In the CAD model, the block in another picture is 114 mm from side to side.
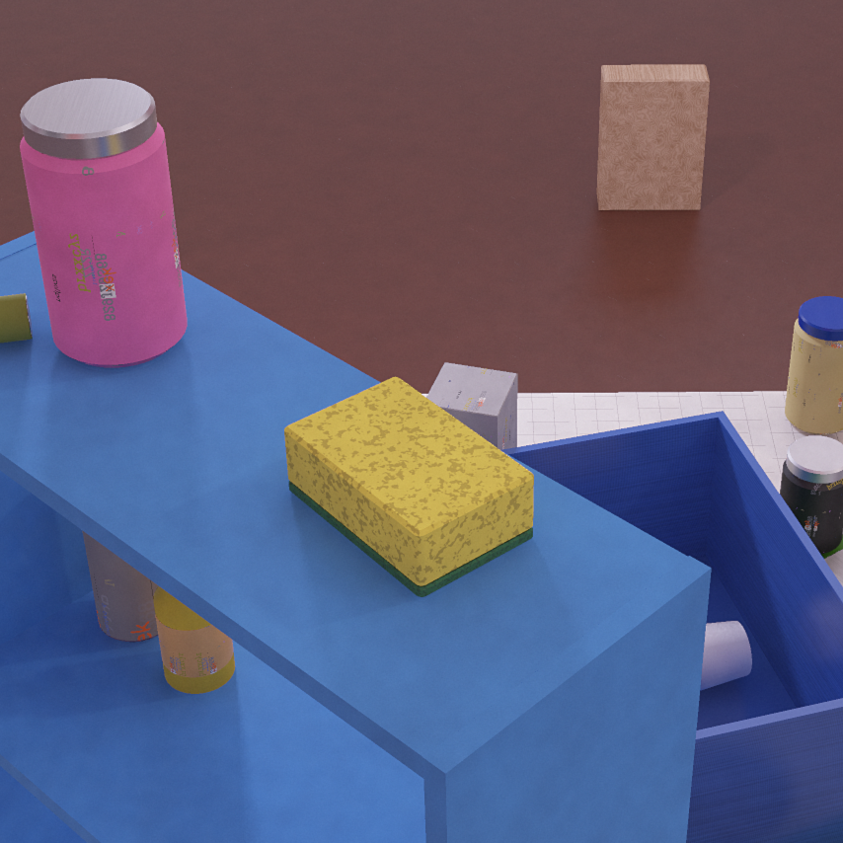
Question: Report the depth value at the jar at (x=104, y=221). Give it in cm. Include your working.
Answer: Actual size ≈ 7.3 cm
Edge pixels: (35, 234), (173, 211)
Size in the image = √((173 − 35)² + (234 − 211)²) = 140 px
Focal length ≈ 1790 px
Distance from the camera = focal length × actual size ÷ size in the image = 1790 × 7.3 ÷ 140 = 93.3 cm
